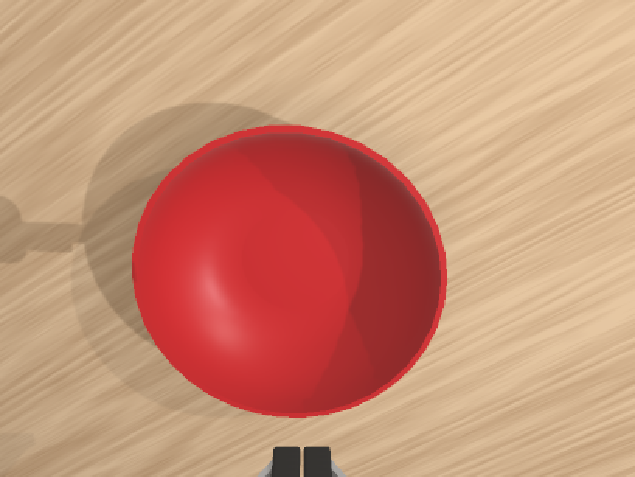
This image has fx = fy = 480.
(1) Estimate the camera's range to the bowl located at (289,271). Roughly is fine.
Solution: 0.28 meters
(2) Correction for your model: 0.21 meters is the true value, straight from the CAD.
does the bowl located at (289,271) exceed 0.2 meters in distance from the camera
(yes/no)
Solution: Yes
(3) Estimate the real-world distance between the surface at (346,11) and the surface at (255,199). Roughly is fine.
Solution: 0.08 meters
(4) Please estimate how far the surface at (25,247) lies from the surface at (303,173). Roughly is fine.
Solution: 0.13 meters
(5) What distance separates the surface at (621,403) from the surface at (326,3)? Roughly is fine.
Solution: 0.22 meters
